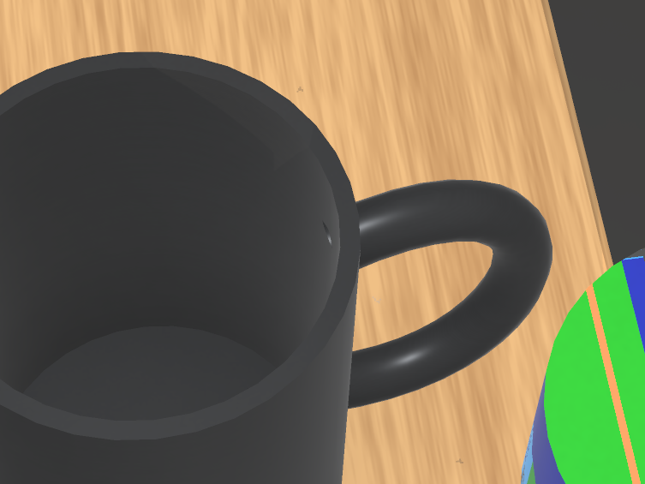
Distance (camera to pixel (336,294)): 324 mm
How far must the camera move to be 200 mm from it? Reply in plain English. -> It works out to 124 mm.
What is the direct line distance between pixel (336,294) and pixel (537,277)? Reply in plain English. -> It comes to 57 mm.
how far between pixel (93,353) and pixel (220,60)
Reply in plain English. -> 73 mm
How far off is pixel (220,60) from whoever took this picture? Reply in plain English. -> It's 453 mm away.
